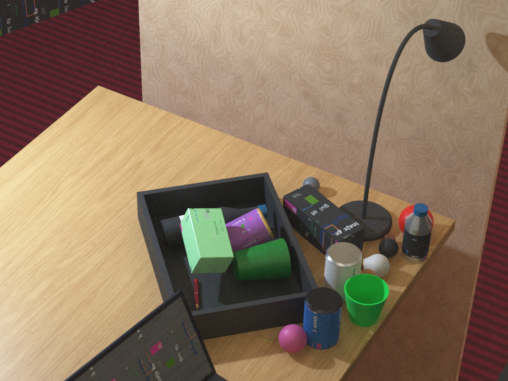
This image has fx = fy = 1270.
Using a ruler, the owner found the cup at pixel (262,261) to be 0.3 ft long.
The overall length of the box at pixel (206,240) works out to 0.3 ft.
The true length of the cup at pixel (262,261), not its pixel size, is 0.3 ft.
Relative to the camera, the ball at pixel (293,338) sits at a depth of 6.3 ft.
